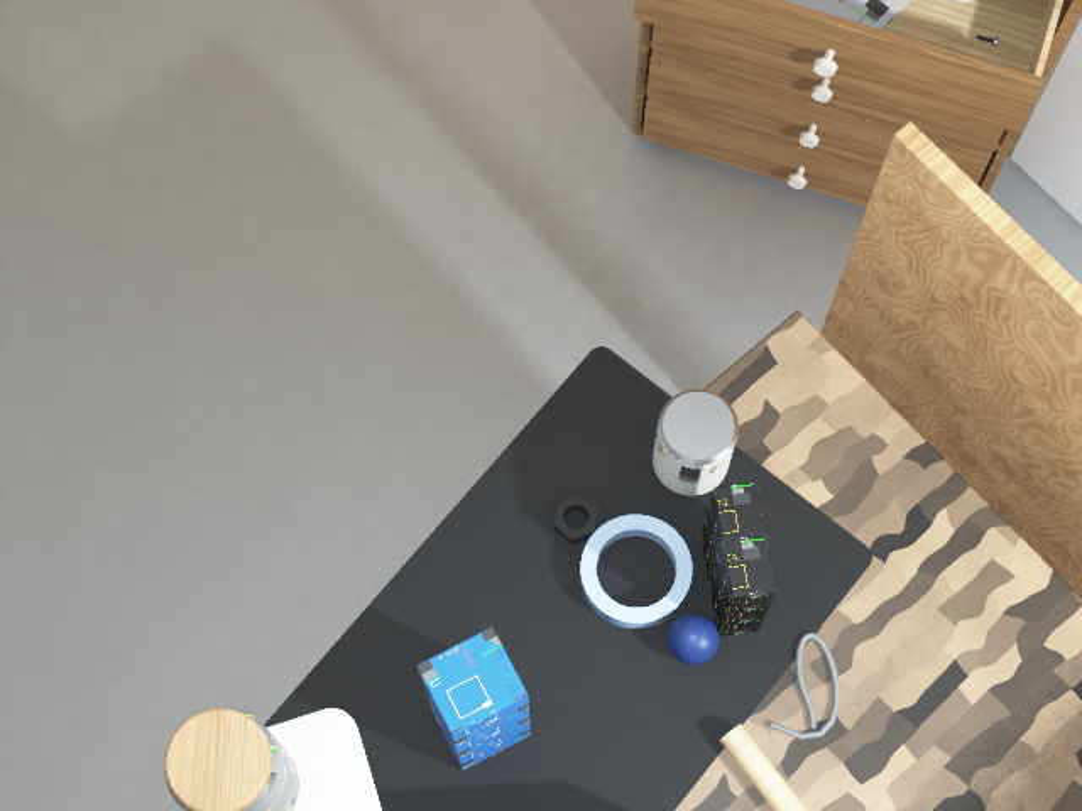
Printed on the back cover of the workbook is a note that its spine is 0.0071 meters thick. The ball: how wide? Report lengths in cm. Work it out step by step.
Distance from the camera ≈ 176.2 cm
Edges: (668, 639), (717, 639)
Span in the image = 717 - 668 = 49 px
Focal length ≈ 1910 px
Actual span = distance from the camera · span in the image / focal length = 176.2 · 49 / 1910 = 4.5 cm
